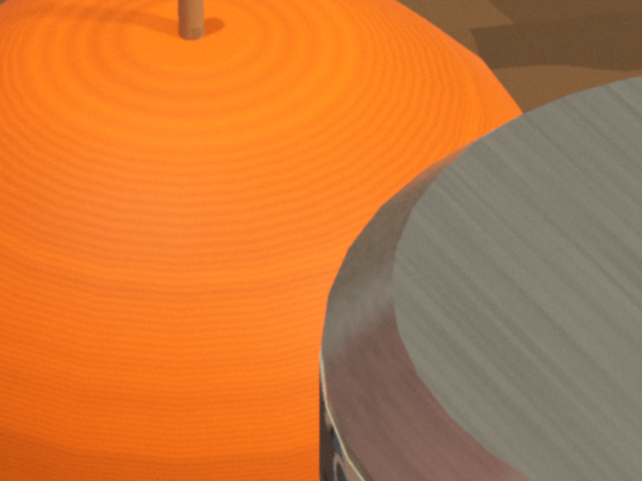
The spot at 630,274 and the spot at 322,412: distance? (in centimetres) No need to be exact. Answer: roughly 2 centimeters
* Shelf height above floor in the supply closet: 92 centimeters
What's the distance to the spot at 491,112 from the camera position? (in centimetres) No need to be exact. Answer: roughly 33 centimeters
